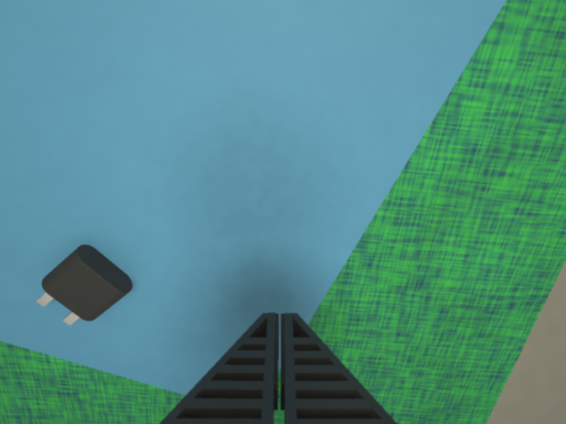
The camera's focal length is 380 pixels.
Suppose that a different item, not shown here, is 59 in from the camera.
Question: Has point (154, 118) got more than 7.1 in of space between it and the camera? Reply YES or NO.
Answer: YES

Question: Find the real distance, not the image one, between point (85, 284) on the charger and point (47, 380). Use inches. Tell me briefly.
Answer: approx 5 in

